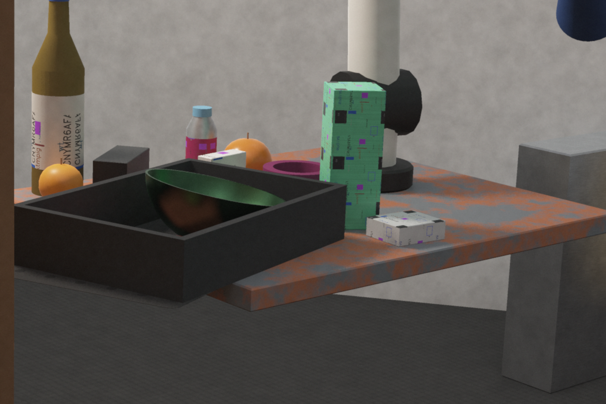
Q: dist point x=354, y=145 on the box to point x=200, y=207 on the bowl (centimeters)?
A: I get 29 cm.
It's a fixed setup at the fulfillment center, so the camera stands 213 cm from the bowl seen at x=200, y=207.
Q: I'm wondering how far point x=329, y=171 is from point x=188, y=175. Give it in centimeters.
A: It comes to 21 cm.
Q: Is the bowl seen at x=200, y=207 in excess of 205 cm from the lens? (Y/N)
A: Y.
